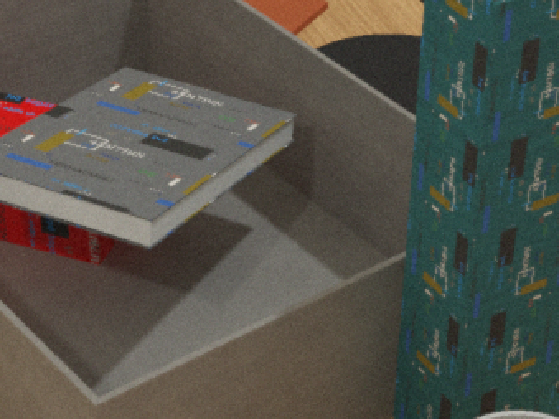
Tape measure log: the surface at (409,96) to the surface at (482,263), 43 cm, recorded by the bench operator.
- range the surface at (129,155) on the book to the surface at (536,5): 31.9 cm.
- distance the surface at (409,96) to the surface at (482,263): 43 cm.
